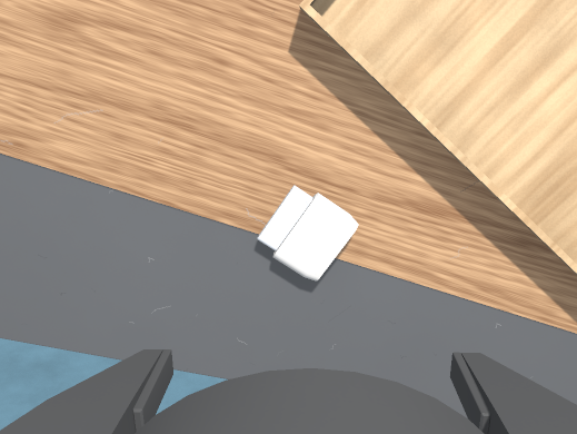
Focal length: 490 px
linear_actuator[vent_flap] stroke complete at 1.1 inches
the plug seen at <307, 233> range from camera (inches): 8.9
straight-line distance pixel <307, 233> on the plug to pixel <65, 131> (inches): 4.7
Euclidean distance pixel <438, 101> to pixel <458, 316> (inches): 4.2
